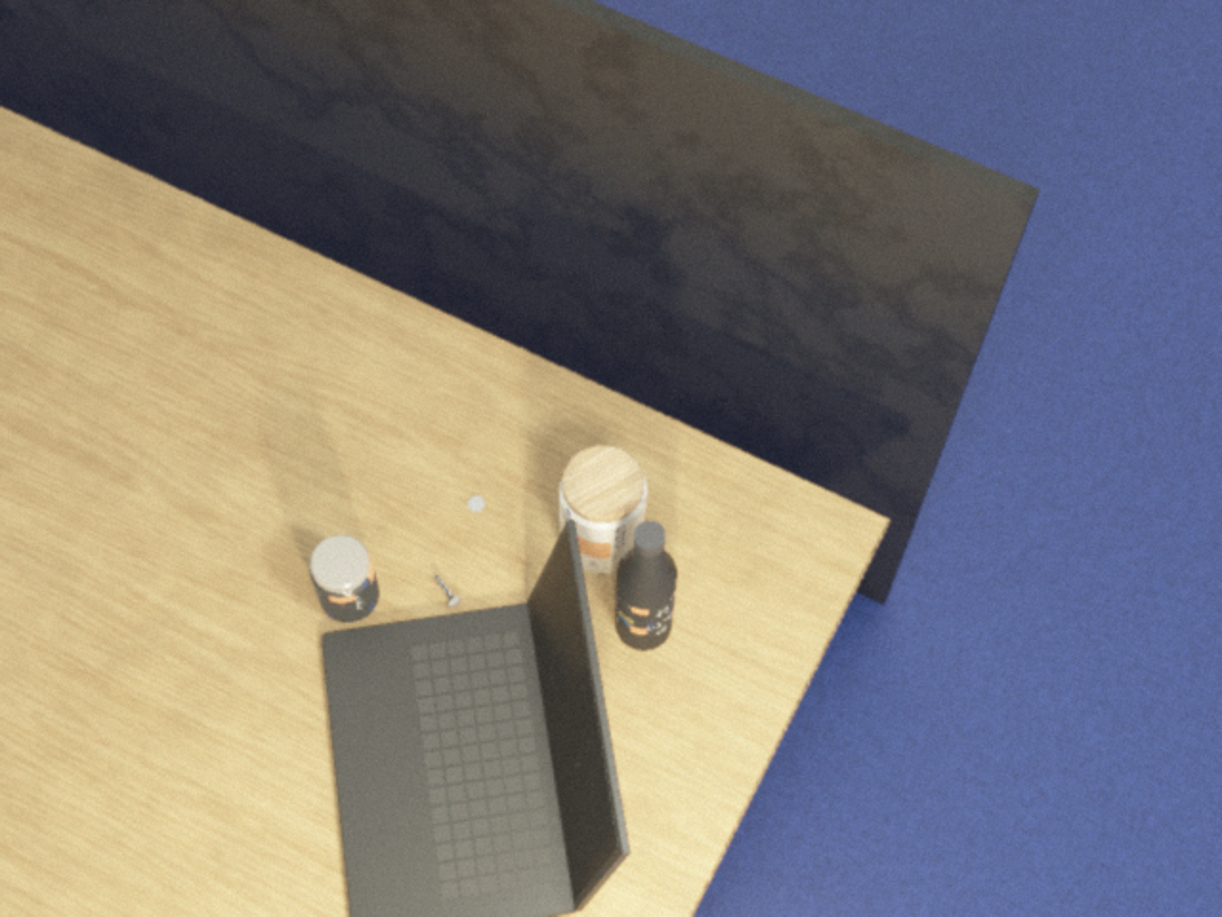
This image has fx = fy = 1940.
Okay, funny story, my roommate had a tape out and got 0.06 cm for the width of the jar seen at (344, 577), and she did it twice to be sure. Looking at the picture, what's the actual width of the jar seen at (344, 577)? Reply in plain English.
It looks closer to 0.06 m, so I'd double-check that 0.06 cm.
